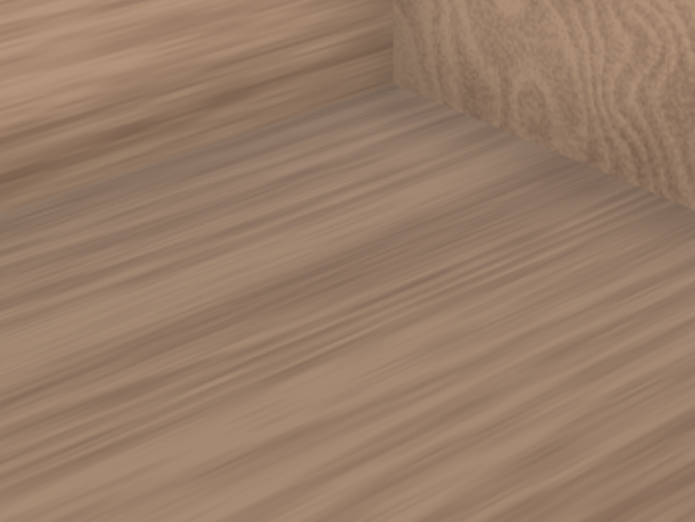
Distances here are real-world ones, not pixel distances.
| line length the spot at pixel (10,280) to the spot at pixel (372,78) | 18.1 cm |
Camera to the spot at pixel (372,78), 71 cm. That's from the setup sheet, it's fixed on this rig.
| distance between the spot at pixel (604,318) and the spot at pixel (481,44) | 15.9 cm |
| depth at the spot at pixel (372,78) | 71 cm |
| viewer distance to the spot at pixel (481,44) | 67.1 cm |
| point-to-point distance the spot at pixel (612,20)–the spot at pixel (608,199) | 6.1 cm |
